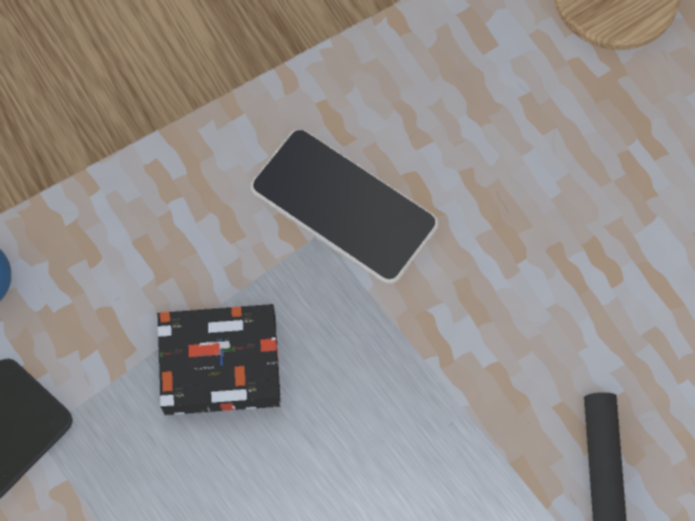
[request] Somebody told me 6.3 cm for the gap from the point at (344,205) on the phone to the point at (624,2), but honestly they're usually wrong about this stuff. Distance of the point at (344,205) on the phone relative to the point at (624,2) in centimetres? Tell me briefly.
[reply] Approximately 29.3 cm.
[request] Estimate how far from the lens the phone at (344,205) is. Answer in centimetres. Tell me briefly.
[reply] Looks like 125.1 cm.
